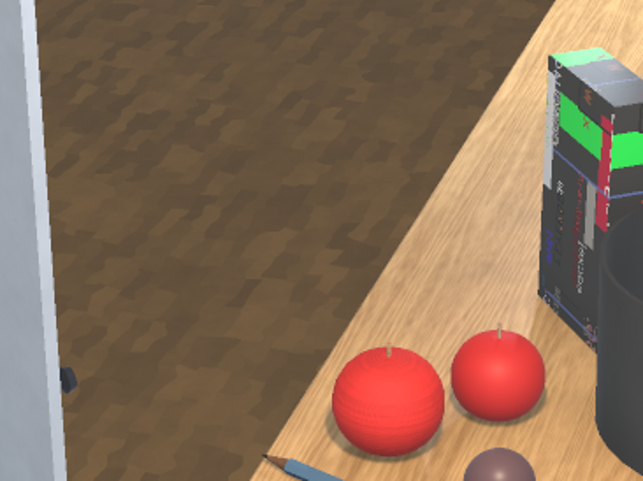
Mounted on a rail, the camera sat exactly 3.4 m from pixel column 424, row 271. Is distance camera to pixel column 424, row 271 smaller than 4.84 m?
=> Yes.
